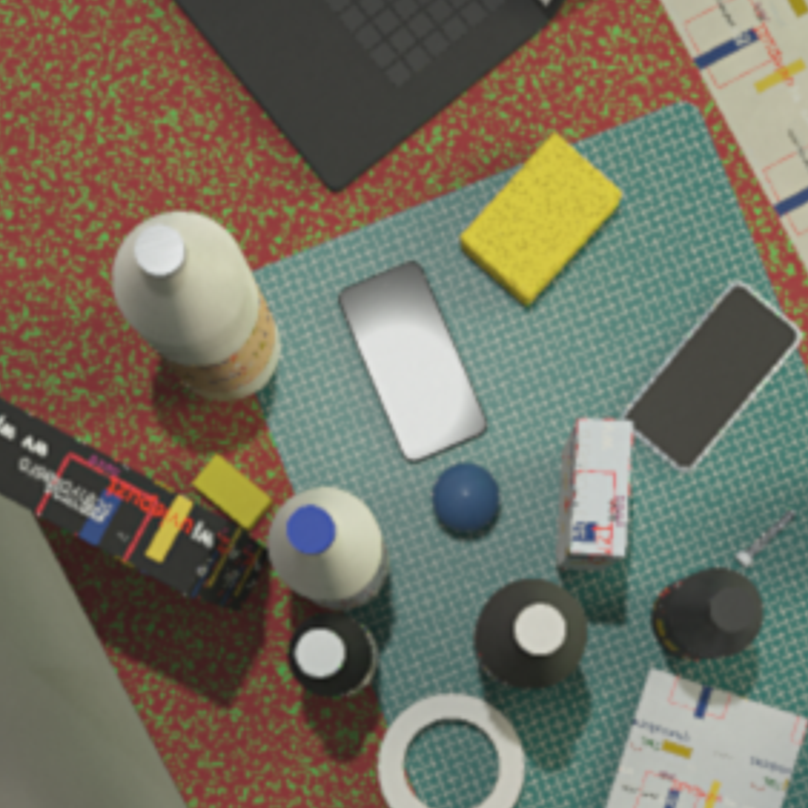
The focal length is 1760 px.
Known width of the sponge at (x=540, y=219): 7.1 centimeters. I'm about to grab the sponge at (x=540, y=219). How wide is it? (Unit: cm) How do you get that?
True size ≈ 7.1 cm (from the question)
No estimate is needed, so the answer is 7.1 cm.
